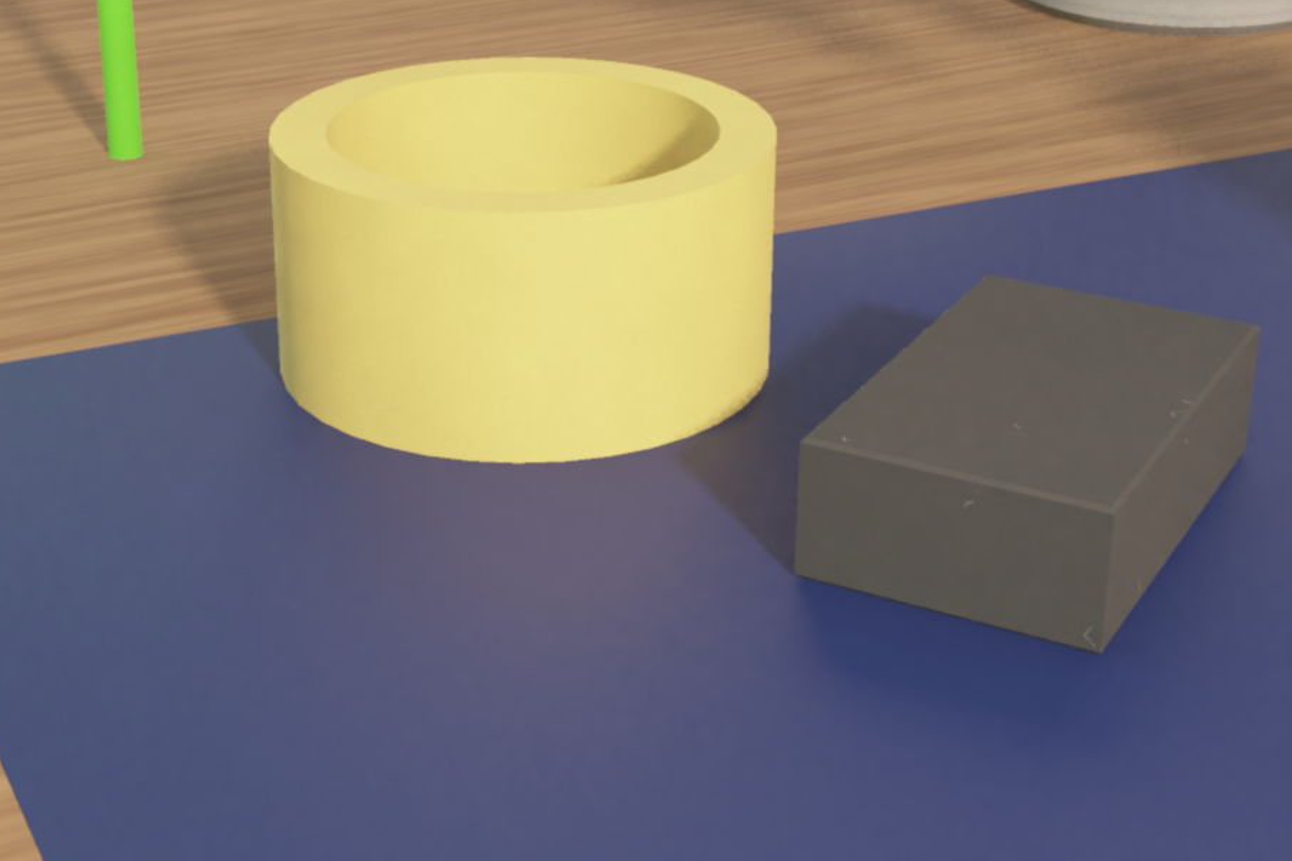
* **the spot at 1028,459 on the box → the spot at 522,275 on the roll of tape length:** 3.8 in
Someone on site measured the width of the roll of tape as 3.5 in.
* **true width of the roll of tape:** 3.5 in
